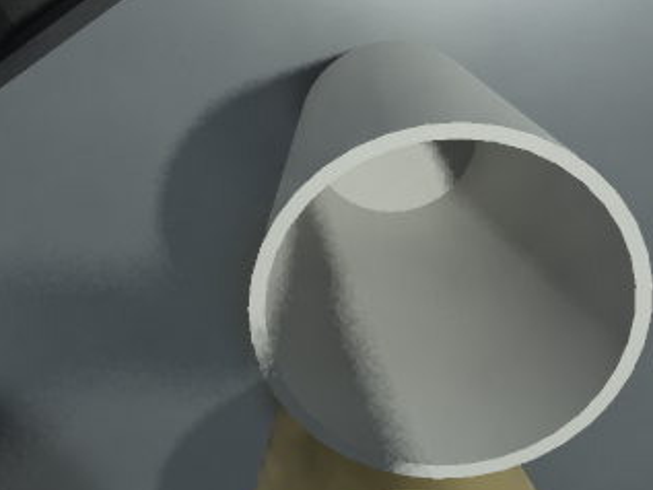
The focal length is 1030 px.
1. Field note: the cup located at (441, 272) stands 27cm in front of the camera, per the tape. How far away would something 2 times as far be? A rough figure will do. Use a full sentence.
That would be 54cm.
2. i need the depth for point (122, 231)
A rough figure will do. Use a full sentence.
In camera coordinates, point (122, 231) has a depth of 30cm.
